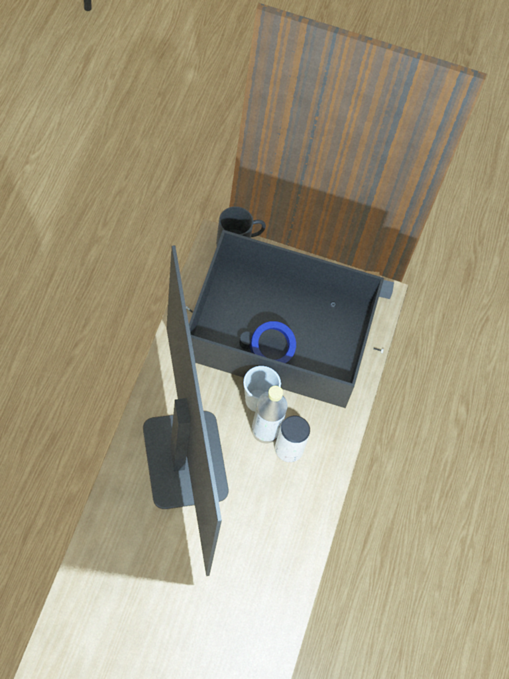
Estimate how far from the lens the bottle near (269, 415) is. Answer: Around 2.52m.
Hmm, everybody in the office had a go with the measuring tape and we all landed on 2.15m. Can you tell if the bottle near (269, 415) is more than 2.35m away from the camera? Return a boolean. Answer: False
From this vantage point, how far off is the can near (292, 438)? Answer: Around 2.16m.
